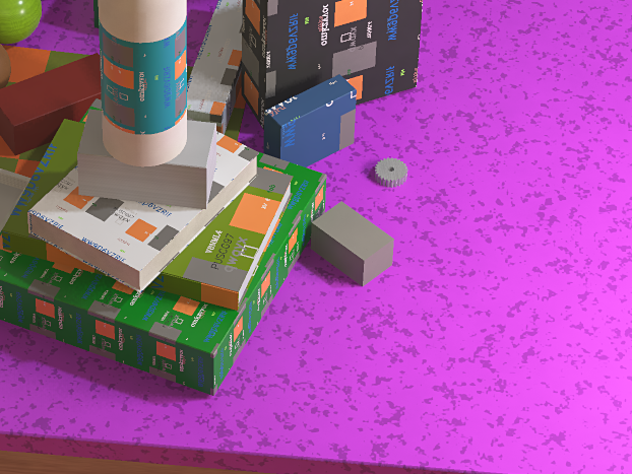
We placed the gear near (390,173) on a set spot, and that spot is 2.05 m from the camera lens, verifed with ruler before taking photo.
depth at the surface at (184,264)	1.91 m
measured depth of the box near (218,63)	2.09 m
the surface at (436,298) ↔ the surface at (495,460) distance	0.14 m
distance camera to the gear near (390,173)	2.05 m
